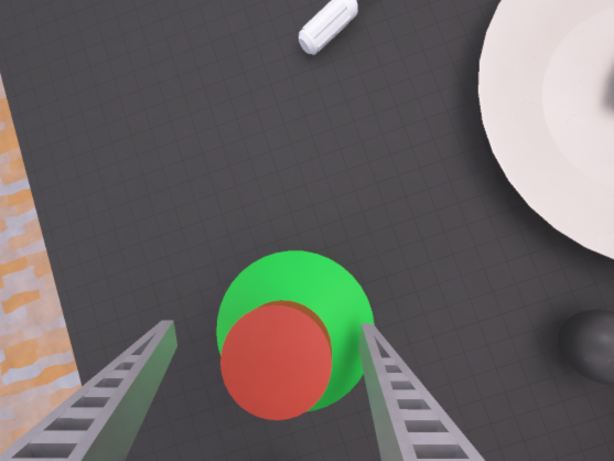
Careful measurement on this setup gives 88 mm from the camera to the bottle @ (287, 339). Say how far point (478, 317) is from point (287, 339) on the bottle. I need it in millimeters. It comes to 183 mm.
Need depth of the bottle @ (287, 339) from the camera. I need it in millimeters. That's 88 mm.
